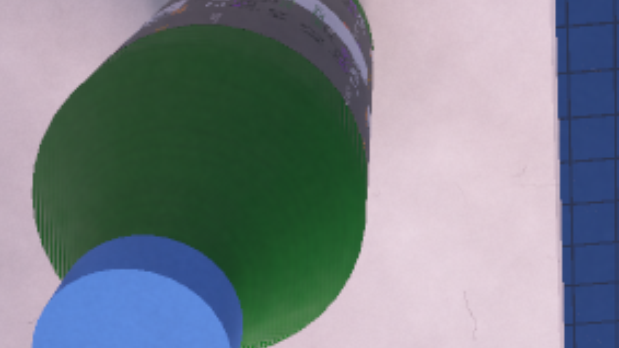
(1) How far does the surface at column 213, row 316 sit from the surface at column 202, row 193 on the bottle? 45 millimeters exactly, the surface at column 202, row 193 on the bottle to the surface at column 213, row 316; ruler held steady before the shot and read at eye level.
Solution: 45 millimeters
